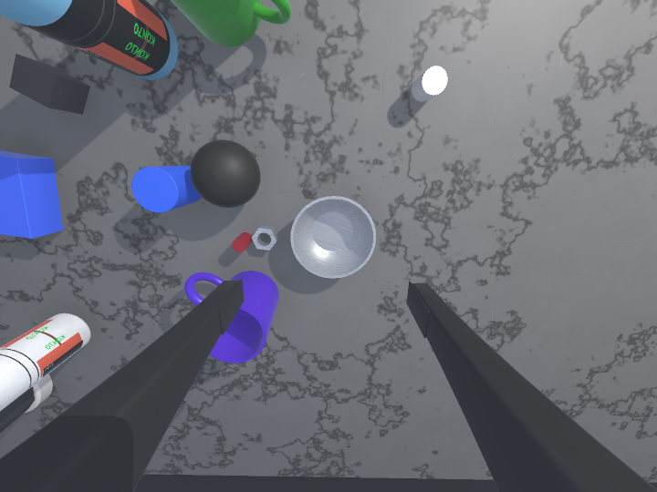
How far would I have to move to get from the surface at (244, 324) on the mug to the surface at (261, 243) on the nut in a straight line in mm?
about 108 millimeters
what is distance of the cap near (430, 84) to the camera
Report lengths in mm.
about 256 millimeters
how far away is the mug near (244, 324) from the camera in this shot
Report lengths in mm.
about 343 millimeters
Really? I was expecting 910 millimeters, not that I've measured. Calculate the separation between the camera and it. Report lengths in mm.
about 343 millimeters
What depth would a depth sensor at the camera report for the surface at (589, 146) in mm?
about 306 millimeters
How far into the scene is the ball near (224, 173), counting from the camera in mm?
about 245 millimeters
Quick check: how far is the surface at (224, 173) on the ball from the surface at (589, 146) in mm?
about 396 millimeters
